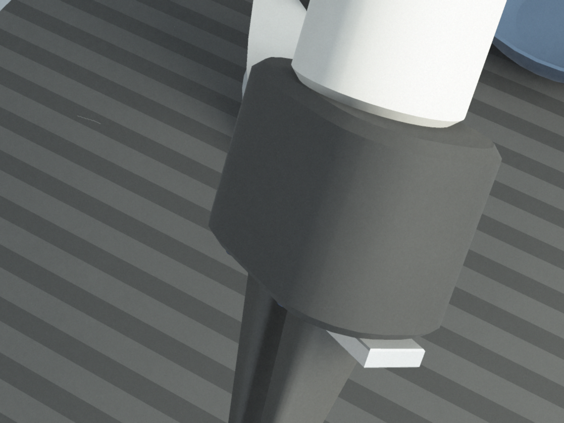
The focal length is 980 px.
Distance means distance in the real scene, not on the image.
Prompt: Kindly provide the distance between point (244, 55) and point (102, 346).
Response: About 24.4 cm.

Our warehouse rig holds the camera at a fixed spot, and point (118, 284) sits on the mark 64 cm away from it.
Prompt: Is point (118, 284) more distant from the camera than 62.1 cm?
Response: Yes.

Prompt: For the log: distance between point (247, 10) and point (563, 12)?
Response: About 25.4 cm.

